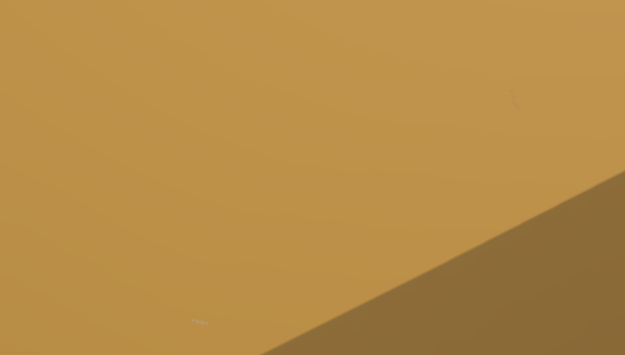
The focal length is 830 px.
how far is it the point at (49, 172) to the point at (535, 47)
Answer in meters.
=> 0.062 m
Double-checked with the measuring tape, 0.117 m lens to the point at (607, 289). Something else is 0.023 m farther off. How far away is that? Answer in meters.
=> 0.14 m
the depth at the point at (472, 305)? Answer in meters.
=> 0.117 m
